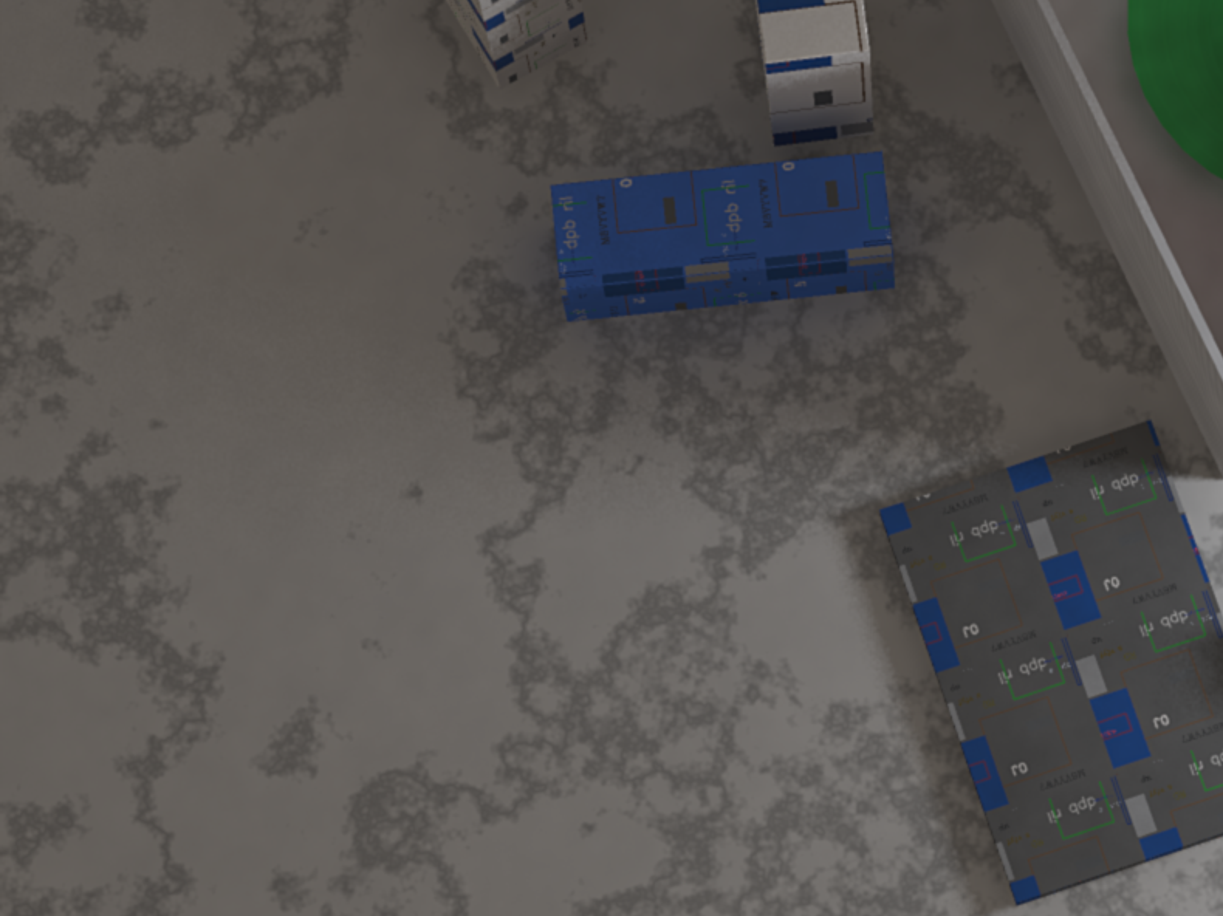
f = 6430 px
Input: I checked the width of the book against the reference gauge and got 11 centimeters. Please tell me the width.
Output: 11 centimeters
